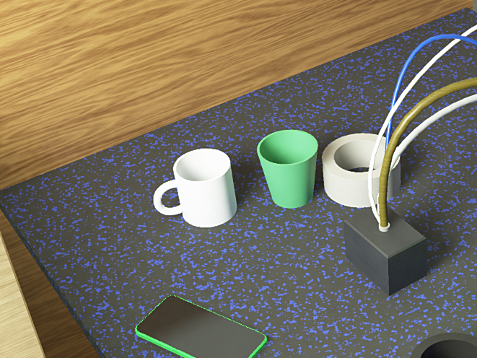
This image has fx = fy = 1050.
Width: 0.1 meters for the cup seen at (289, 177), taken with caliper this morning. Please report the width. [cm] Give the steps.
Physical span = 10.0 cm (given)
Answer: 10.0 cm
